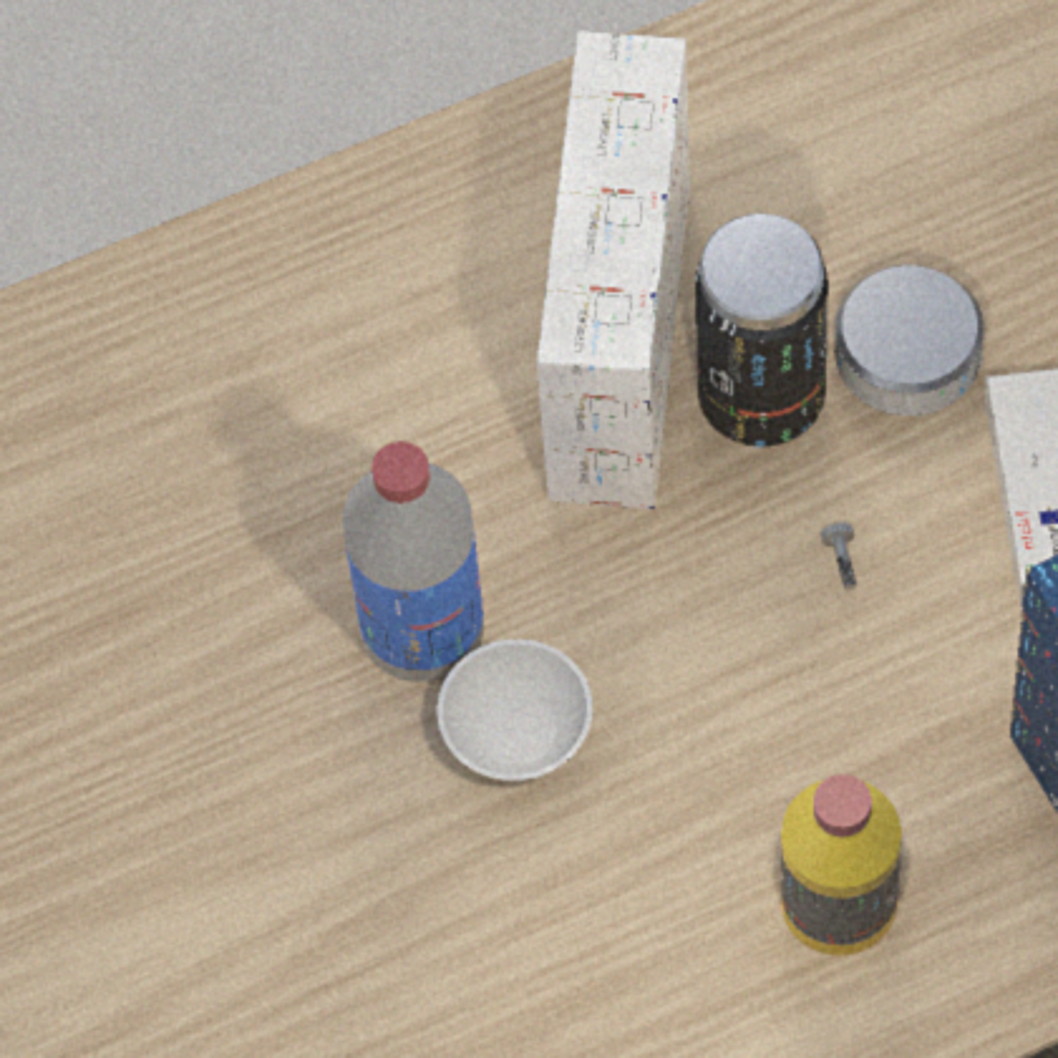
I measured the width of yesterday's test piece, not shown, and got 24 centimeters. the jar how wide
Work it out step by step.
Depth ≈ 275.2 cm
Opposite edges: (696, 329), (824, 329)
Span in the image = 824 − 696 = 128 px
Focal length ≈ 5000 px
Real span = depth × span in the image / focal length = 275.2 × 128 / 5000 = 7.0 cm
